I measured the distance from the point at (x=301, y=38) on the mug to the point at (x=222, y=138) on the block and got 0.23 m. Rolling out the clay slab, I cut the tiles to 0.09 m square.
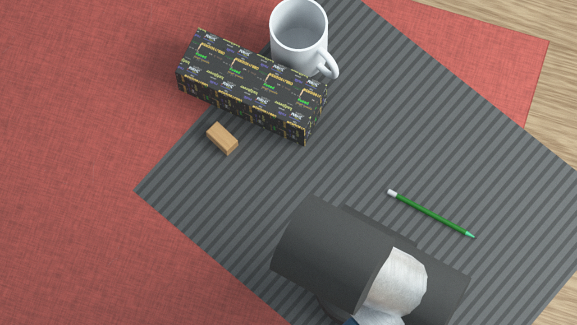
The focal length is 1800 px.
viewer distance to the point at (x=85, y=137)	3.02 m
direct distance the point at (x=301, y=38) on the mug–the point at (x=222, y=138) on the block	0.23 m
